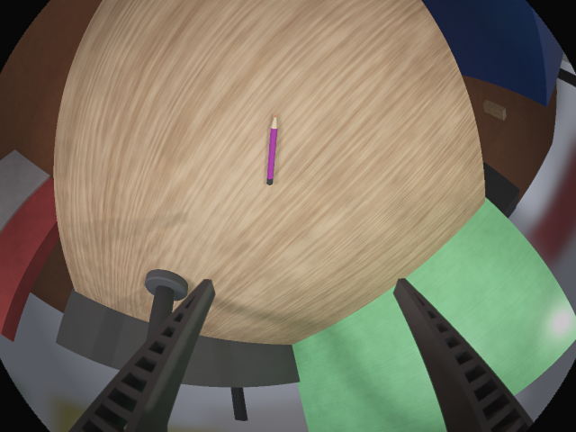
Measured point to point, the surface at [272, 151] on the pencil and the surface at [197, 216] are 13.4 centimetres apart.
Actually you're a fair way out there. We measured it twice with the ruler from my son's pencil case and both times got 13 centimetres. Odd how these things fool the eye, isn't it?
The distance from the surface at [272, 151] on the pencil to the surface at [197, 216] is 13 centimetres.
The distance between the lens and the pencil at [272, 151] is 20.4 centimetres.
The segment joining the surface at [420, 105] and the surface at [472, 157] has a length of 20.9 centimetres.
